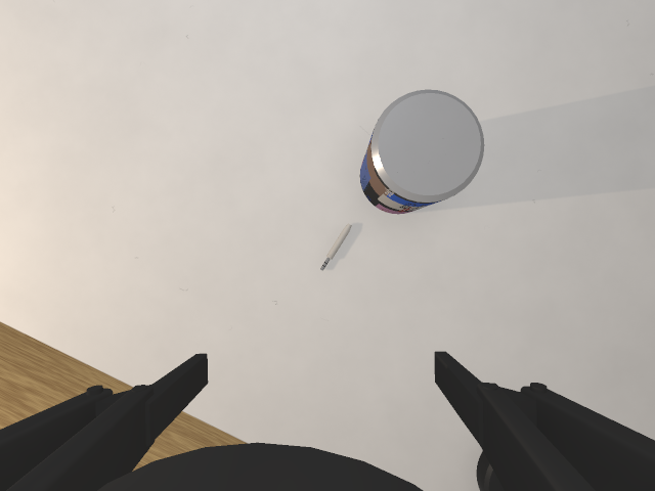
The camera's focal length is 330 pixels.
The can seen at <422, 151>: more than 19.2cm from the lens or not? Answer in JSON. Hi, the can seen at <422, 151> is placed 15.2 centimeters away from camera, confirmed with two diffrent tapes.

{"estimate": false}

